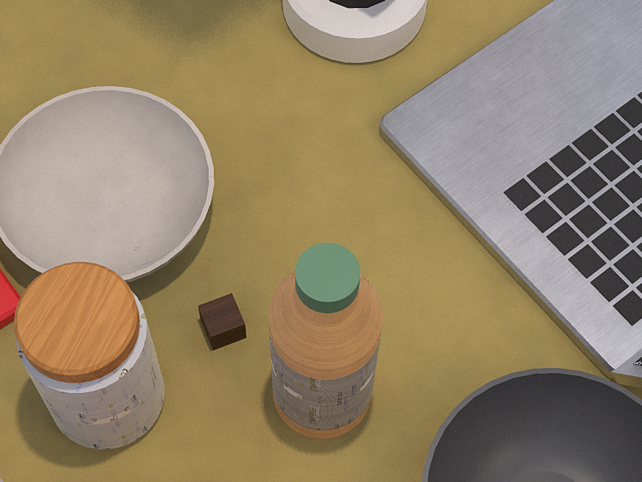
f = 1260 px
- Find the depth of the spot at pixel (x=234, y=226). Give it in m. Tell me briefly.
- It's 0.768 metres away.
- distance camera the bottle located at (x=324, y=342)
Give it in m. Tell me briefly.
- Roughly 0.598 metres.
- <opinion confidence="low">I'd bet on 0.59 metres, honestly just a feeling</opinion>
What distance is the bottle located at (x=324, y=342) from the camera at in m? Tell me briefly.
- The depth is 0.598 metres.
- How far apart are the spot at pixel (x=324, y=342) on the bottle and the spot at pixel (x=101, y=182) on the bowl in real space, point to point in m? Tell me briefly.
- ~0.239 metres
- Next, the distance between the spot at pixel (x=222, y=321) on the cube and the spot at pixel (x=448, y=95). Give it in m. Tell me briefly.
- Just about 0.21 metres.
